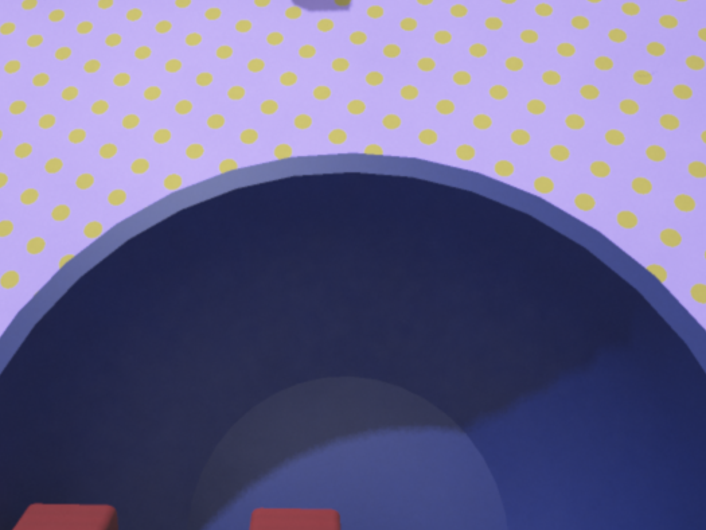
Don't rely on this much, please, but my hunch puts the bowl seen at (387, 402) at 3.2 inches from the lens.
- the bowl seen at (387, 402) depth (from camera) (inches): 4
